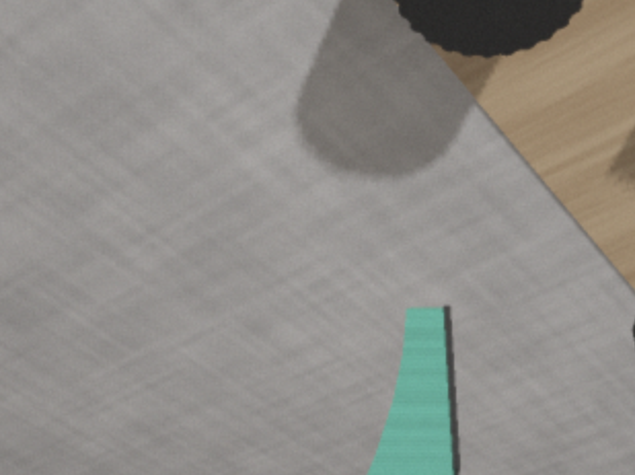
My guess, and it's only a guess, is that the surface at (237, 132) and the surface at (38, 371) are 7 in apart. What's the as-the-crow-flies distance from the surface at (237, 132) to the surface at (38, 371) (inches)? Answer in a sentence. In the real scene, the surface at (237, 132) and the surface at (38, 371) are separated by 6 in, point to point.
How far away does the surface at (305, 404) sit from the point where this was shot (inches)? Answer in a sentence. The camera depth at the surface at (305, 404) is 16 in.
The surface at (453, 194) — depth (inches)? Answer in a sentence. Along the camera's viewing axis, the surface at (453, 194) is 12 in out.
